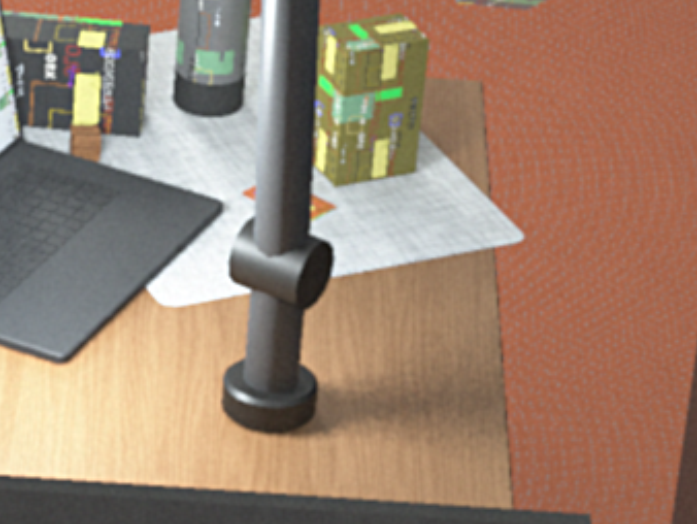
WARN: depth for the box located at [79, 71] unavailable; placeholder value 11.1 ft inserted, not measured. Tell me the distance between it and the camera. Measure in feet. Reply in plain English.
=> In camera coordinates, the box located at [79, 71] has a depth of 14.6 ft.
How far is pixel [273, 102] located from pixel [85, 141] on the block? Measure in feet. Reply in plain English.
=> Going straight from pixel [85, 141] on the block to pixel [273, 102] covers 2 ft.
